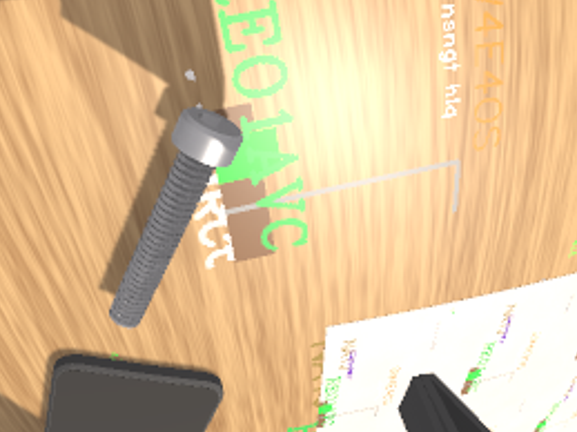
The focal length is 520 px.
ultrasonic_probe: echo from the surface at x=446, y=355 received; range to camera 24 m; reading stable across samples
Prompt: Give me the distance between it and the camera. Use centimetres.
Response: That 24 m doesn't fit this picture. I'd estimate 23.8 cm.

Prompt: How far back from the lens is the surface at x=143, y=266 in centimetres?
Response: 15.6 cm

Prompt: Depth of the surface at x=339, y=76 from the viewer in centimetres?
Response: 15.2 cm

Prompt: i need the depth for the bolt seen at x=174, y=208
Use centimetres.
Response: 14.5 cm

